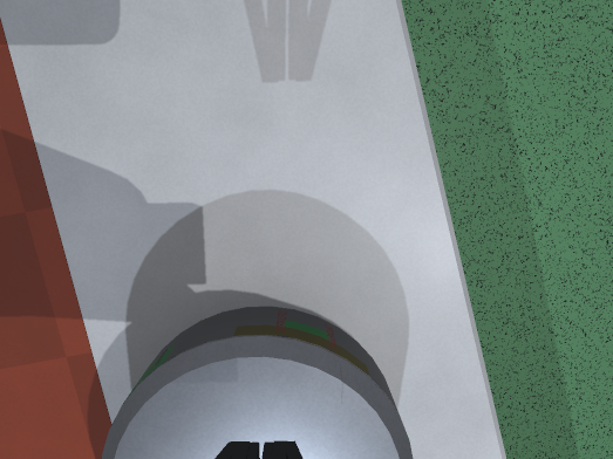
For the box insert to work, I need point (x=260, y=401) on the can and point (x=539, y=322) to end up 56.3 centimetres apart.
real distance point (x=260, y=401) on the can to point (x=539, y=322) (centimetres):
86.5
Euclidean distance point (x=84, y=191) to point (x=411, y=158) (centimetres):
9.9
